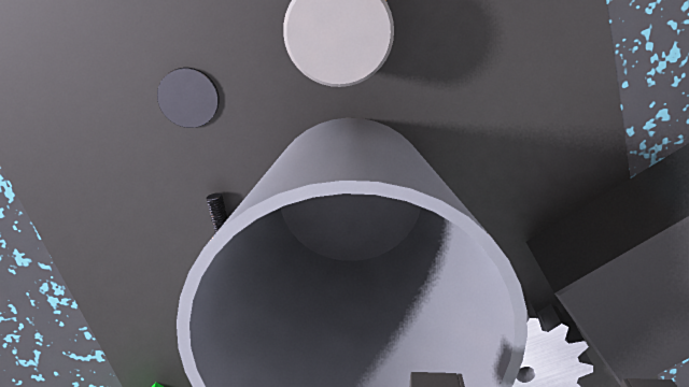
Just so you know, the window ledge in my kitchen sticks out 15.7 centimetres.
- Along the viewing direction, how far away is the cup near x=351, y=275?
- 22.9 centimetres
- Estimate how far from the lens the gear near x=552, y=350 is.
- 24 centimetres
